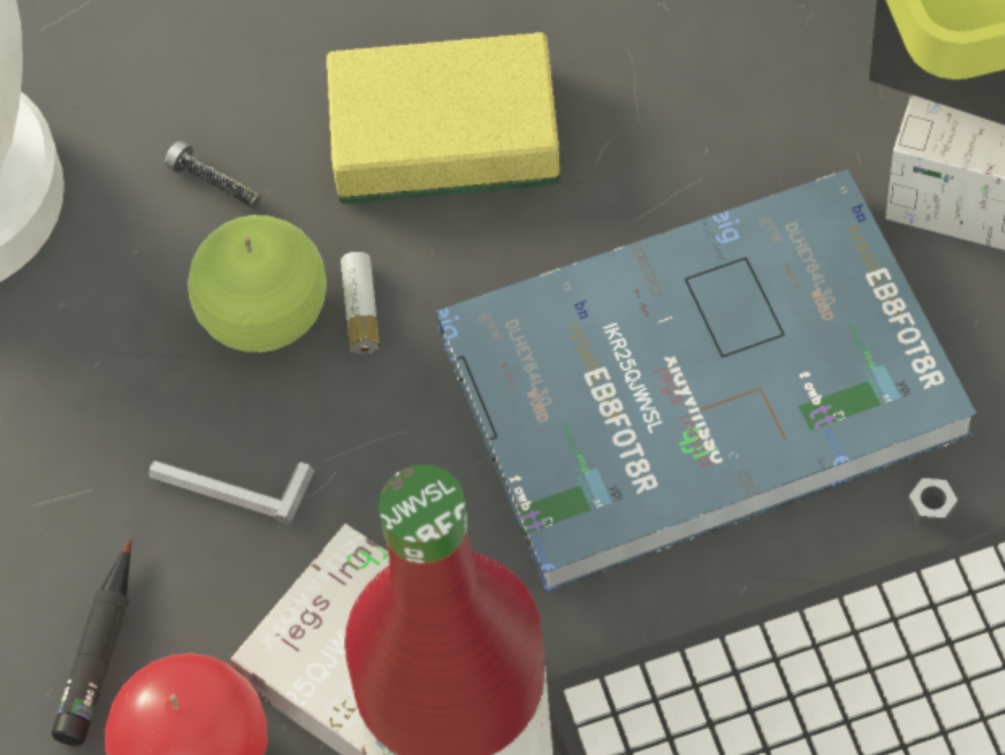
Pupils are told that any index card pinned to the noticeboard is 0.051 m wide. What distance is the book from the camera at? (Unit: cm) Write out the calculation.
Actual span ≈ 21.6 cm
Opposite edges: (490, 452), (913, 296)
Span in pixels = √((913 - 490)² + (452 - 296)²) = 451 px
Focal length ≈ 2880 px
Distance from the camera = focal length · actual span / span in pixels = 2880 · 21.6 / 451 = 137.9 cm
